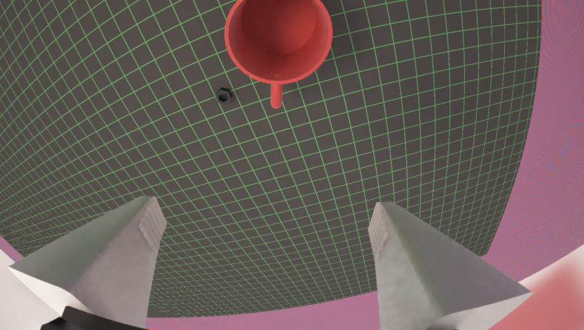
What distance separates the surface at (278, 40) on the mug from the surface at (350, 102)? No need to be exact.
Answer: 11 cm.
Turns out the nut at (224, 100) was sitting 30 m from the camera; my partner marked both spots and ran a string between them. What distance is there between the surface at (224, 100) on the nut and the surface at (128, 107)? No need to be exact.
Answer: 13 cm.
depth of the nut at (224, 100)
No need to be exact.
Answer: About 30 cm, going by the photo. Is 30 m a typo?
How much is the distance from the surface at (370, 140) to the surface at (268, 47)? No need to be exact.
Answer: 18 cm.
